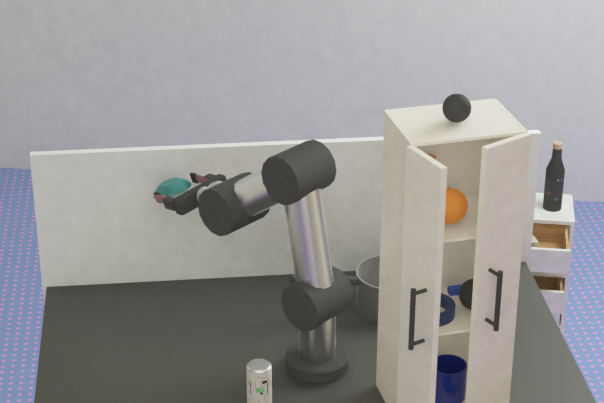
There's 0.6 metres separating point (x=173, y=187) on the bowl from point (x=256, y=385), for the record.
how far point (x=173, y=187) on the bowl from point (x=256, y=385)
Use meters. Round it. 0.6 metres
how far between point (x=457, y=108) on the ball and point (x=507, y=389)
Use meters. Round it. About 0.7 metres
